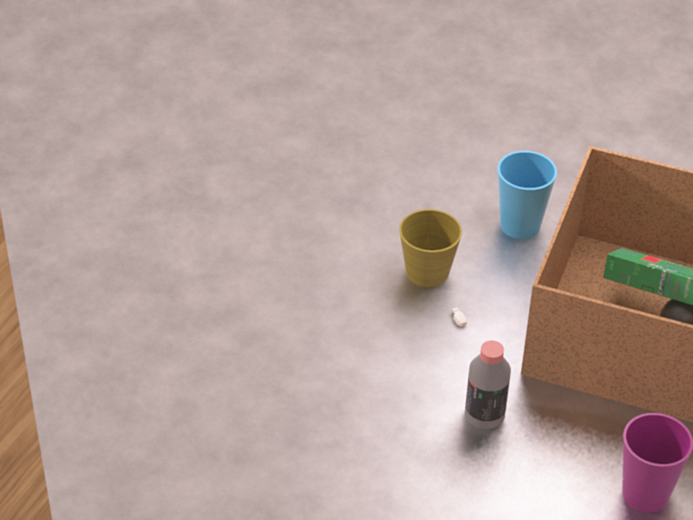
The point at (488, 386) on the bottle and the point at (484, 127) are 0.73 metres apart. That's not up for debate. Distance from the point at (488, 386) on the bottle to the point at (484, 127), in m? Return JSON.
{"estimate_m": 0.73}

